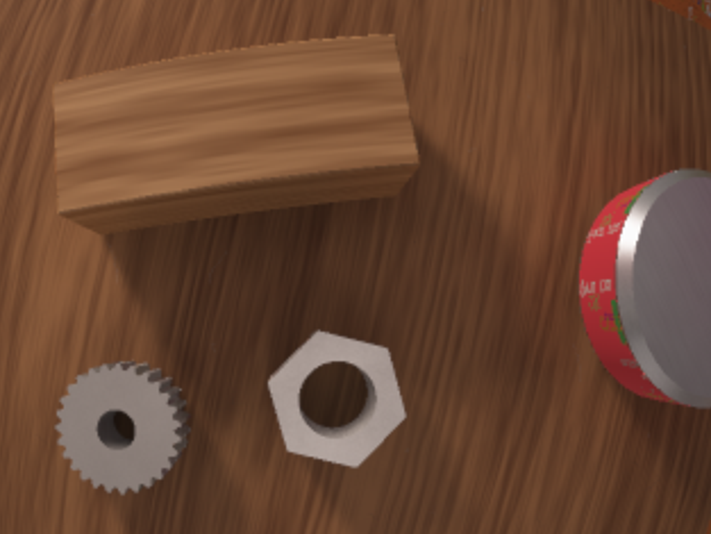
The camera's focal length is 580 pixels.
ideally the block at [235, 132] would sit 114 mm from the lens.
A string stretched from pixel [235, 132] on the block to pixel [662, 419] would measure 193 mm.
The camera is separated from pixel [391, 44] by 167 mm.
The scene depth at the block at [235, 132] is 158 mm.
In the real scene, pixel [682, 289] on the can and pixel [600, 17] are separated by 125 mm, point to point.
